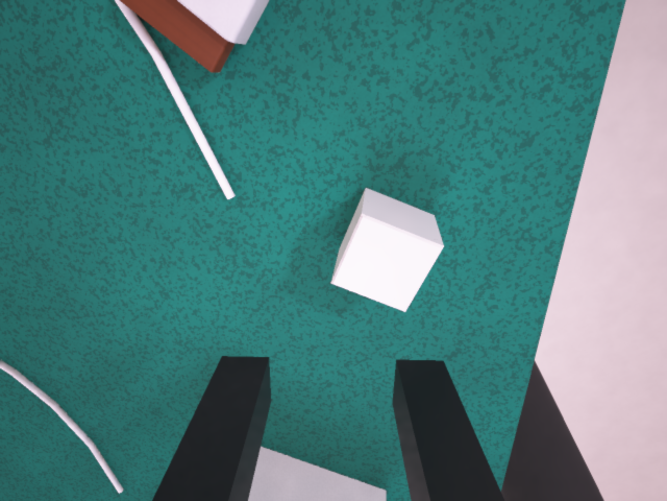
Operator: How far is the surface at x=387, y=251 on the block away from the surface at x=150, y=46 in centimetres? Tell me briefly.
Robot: Around 10cm.
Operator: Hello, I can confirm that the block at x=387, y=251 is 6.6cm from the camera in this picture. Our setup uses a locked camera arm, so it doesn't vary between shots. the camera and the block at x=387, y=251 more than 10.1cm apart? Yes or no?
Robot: No.
